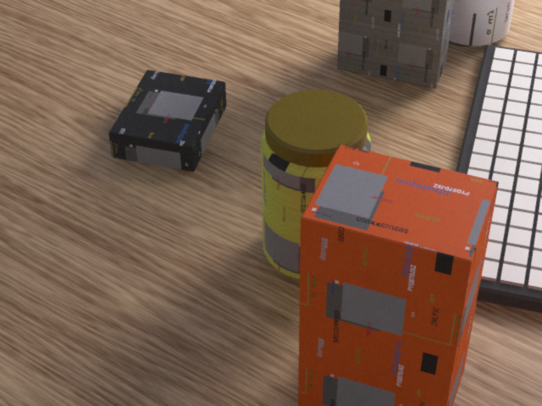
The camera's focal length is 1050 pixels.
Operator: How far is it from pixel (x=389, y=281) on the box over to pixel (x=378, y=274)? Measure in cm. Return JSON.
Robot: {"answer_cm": 0.7}
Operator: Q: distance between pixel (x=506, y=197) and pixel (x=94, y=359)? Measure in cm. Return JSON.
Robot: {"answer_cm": 32.7}
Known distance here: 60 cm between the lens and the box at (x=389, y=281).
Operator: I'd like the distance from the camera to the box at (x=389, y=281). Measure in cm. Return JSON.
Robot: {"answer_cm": 60}
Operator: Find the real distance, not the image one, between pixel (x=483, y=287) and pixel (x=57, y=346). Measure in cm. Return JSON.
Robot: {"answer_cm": 31.4}
